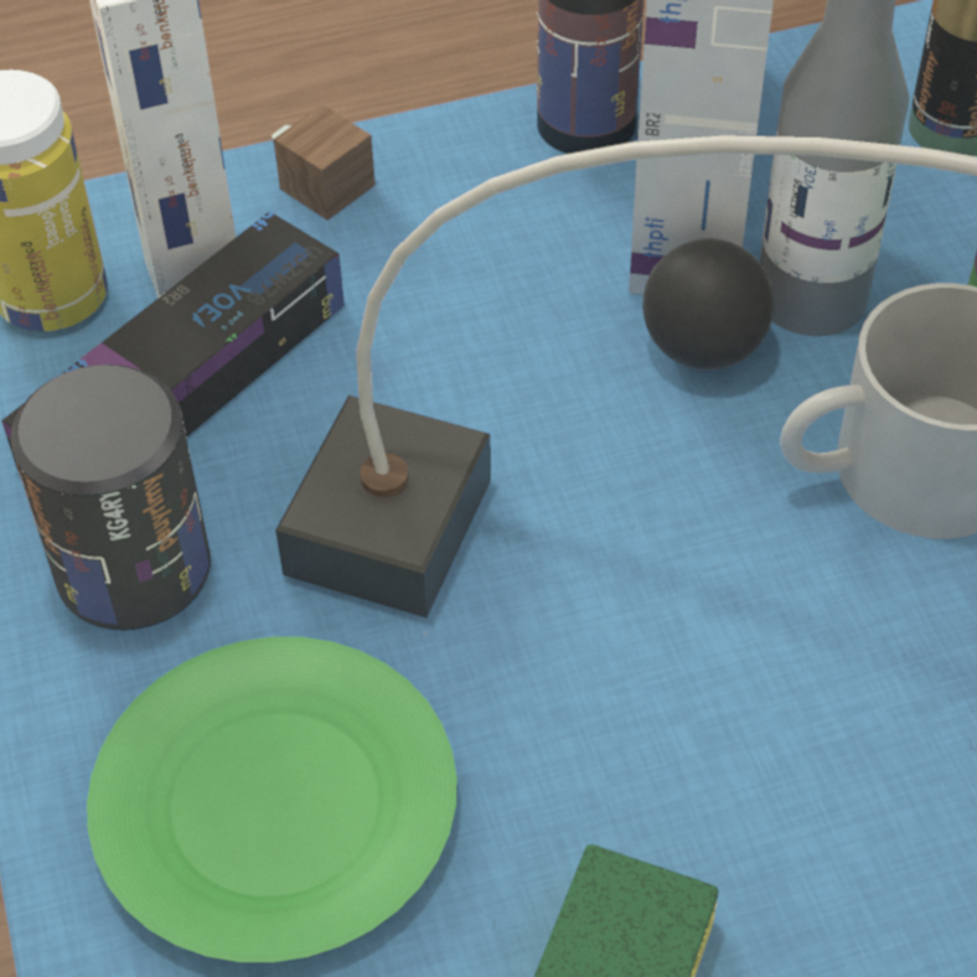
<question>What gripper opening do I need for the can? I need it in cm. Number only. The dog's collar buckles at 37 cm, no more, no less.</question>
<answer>7.1</answer>
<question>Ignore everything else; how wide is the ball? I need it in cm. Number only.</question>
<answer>6.4</answer>
